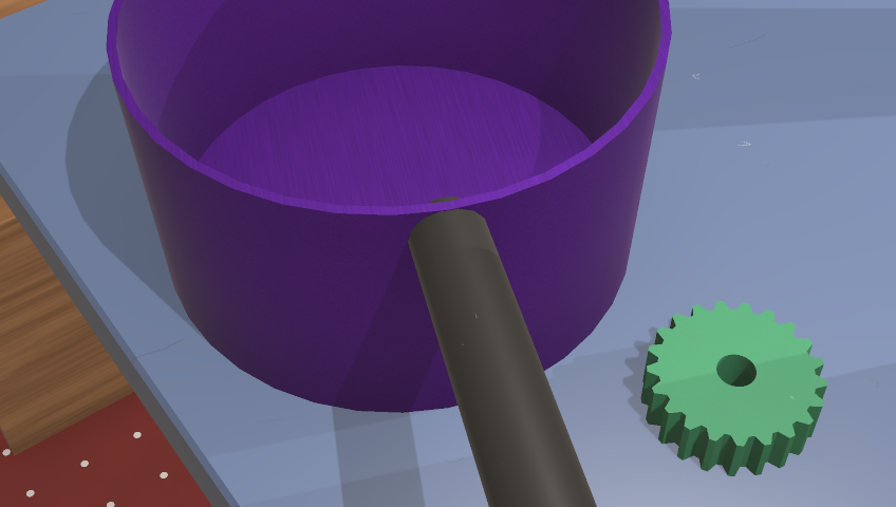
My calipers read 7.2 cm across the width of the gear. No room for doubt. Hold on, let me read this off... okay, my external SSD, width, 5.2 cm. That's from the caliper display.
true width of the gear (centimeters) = 7.2
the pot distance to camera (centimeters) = 65.7
